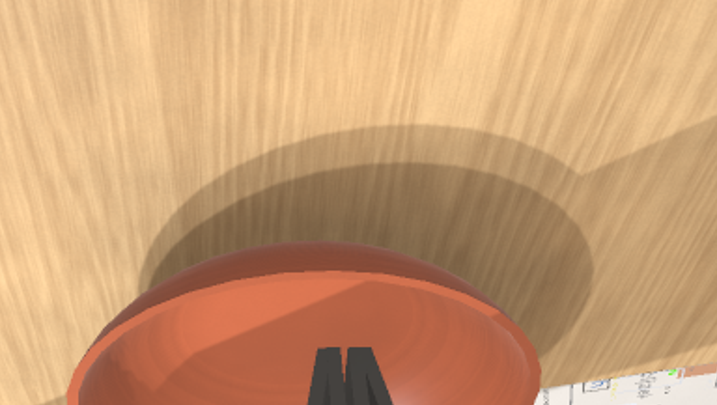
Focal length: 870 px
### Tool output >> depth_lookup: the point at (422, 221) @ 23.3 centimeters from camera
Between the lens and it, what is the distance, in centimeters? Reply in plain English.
The camera is 23.3 centimeters from the point at (422, 221).

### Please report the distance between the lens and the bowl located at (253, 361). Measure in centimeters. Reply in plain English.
26.9 centimeters.

